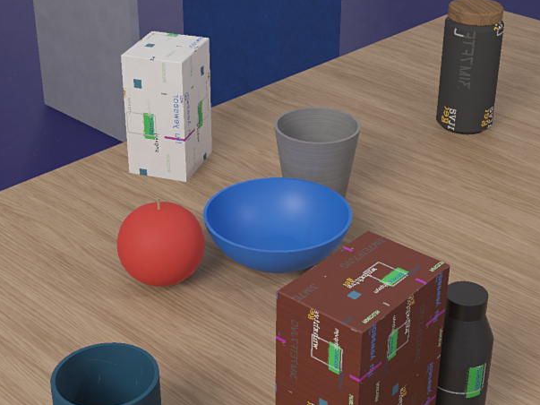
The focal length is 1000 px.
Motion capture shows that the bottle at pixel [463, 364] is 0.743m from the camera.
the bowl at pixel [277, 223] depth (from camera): 1.057m
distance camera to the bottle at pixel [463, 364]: 0.743m
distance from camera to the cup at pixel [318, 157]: 1.044m
